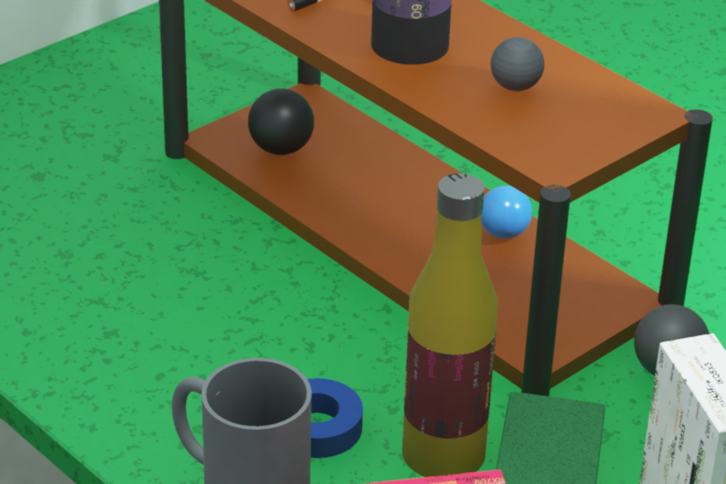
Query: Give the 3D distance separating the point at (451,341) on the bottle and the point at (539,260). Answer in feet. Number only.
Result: 0.3
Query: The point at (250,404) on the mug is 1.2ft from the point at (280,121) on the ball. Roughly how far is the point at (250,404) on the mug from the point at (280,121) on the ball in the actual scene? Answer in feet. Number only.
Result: 1.2
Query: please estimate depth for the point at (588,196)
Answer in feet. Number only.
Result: 5.4
